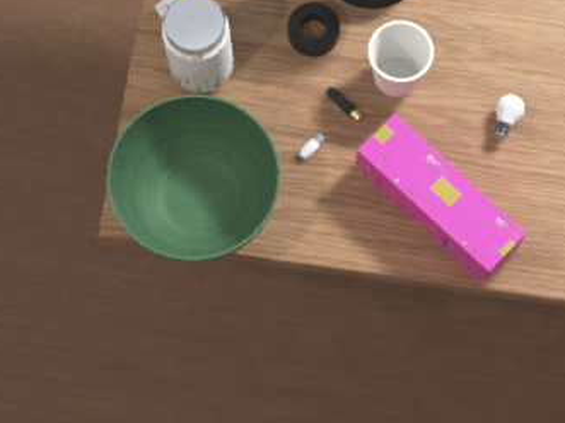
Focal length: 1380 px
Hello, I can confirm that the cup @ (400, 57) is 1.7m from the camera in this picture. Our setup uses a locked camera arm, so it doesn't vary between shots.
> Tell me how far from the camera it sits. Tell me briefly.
1.7m from the camera.
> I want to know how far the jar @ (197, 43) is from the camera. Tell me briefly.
1.58m.
